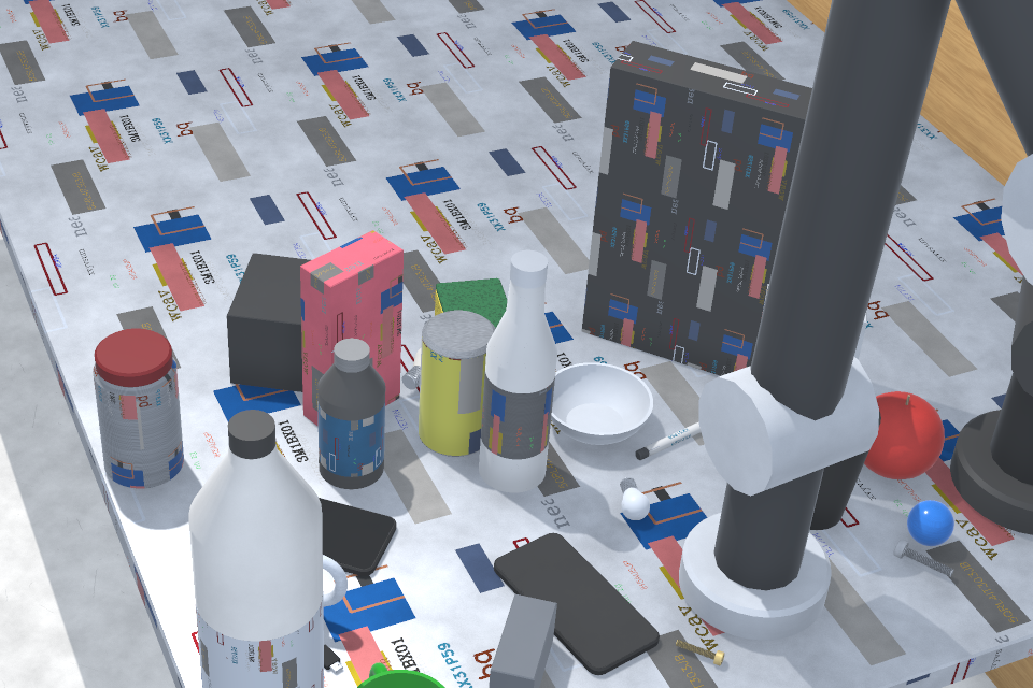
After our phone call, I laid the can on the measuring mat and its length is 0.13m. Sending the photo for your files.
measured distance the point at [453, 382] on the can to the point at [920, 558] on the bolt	0.42m
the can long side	0.13m
